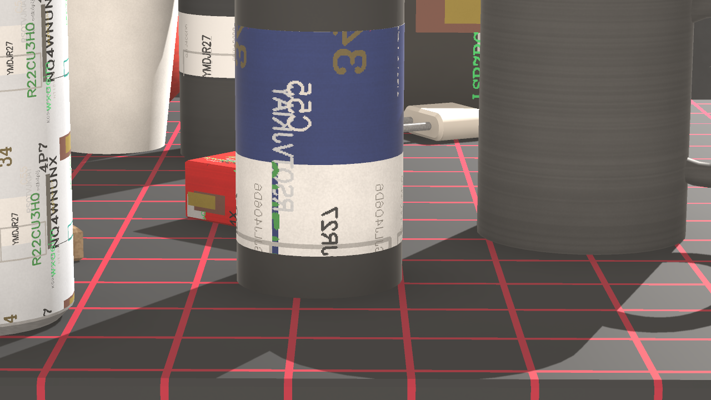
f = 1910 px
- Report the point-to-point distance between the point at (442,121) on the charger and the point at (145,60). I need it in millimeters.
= 156
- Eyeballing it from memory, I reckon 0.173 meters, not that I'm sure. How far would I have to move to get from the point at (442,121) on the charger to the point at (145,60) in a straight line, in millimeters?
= 156
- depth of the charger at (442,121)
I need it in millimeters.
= 978
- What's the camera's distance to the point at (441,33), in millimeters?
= 1031
